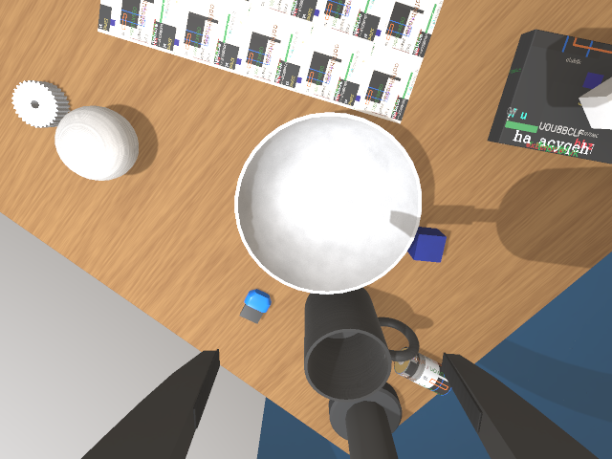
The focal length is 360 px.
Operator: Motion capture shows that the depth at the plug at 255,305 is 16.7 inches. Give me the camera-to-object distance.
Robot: 16.7 inches
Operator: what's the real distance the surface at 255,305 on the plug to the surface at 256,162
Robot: around 6.8 inches
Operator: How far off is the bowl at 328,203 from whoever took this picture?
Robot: around 15.7 inches
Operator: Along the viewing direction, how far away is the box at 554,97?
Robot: around 13.6 inches
